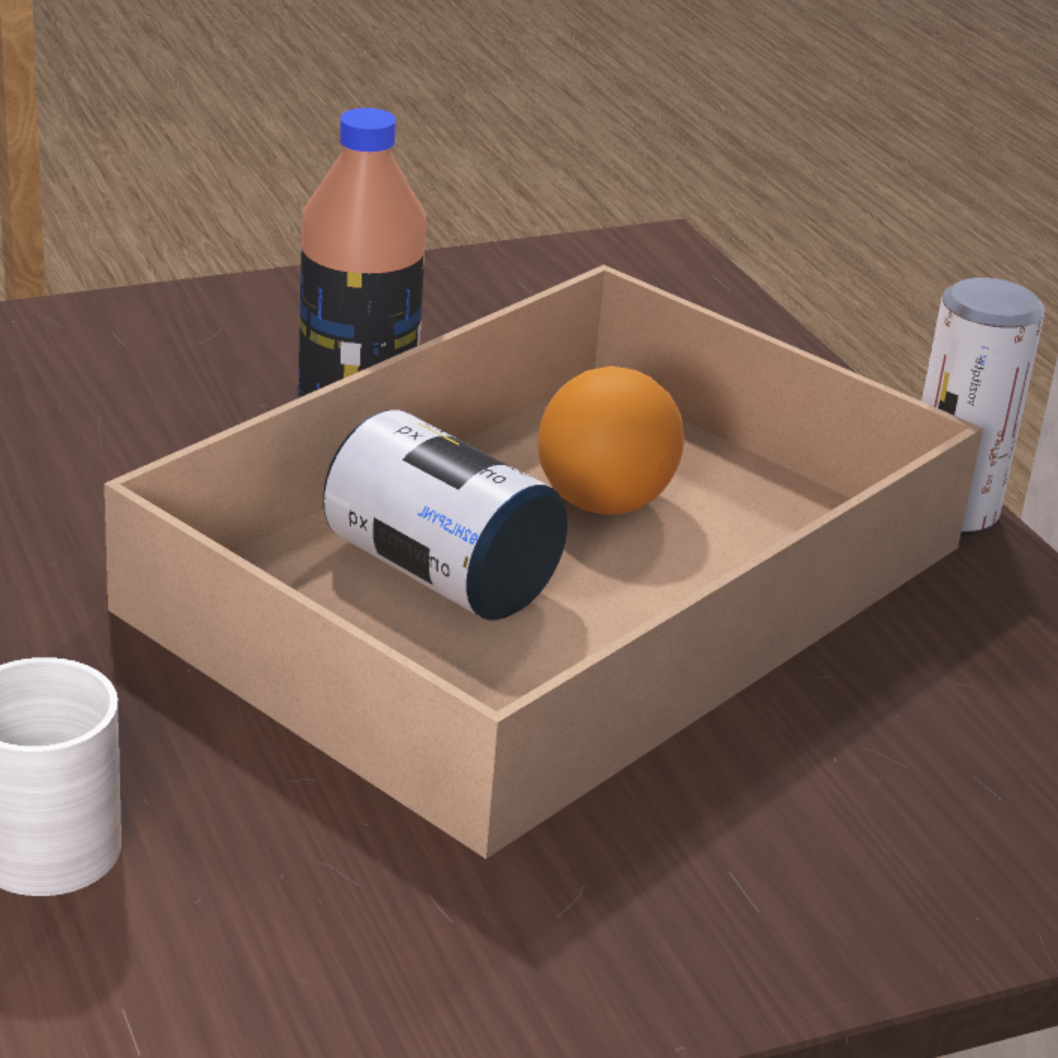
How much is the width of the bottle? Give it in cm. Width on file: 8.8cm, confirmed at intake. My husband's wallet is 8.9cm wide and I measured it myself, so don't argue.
You said it's 8.8 cm.

